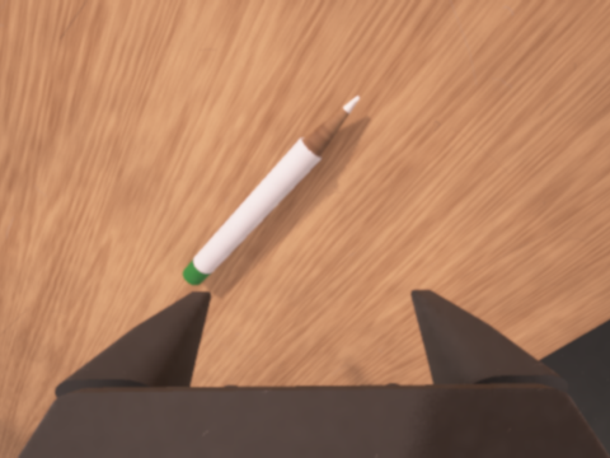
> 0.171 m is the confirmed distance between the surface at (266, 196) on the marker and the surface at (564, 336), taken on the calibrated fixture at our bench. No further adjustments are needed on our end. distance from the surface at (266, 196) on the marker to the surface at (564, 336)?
0.171 m.
